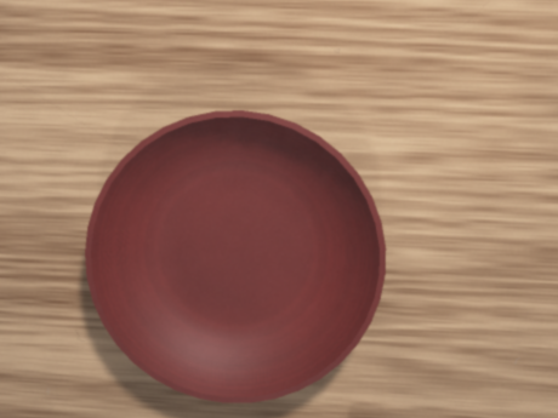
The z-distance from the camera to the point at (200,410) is 30.2 cm.
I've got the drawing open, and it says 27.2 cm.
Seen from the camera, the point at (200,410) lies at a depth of 27.2 cm.
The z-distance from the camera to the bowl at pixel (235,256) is 25.6 cm.
